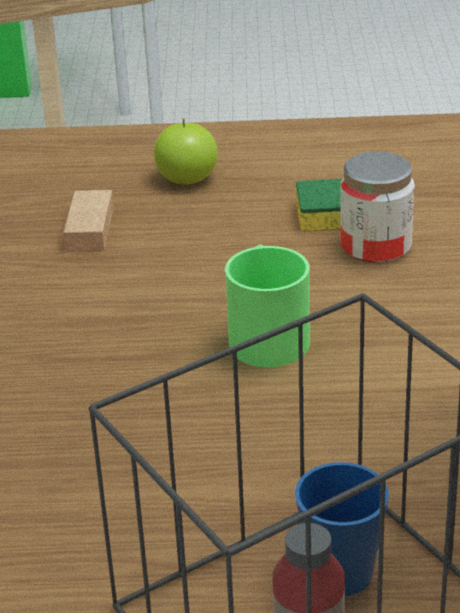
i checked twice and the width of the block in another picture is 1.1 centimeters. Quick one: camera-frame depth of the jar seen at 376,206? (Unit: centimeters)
131.6 centimeters
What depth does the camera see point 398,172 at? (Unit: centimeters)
131.9 centimeters
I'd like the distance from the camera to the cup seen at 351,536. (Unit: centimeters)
93.7 centimeters
